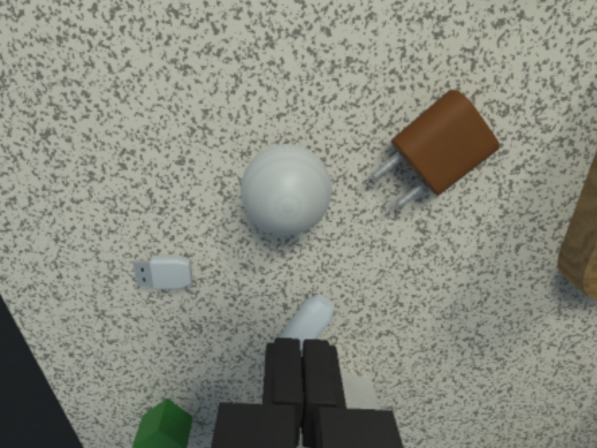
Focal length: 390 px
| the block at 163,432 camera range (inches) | 8.9 |
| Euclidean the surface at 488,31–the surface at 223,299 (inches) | 7.1 |
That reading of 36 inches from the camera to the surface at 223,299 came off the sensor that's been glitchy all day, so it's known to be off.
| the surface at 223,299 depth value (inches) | 8.5 |
